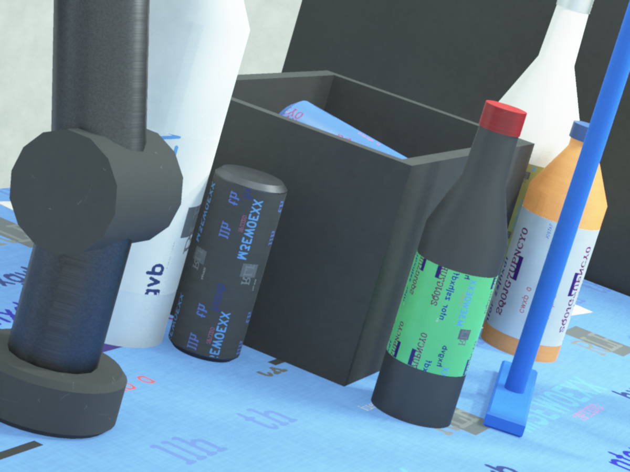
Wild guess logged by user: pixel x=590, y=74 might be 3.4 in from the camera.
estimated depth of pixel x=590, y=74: 79.2 in
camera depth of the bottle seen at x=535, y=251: 64 in
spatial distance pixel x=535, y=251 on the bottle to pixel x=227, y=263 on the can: 14.1 in
